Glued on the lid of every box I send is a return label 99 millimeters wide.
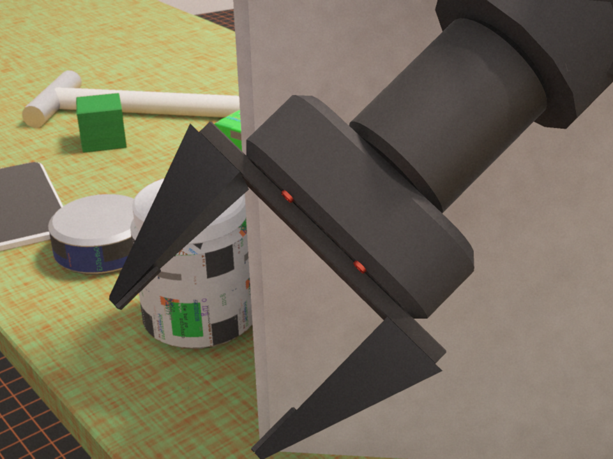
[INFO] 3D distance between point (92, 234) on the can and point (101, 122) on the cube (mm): 236
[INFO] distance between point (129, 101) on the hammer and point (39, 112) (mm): 100
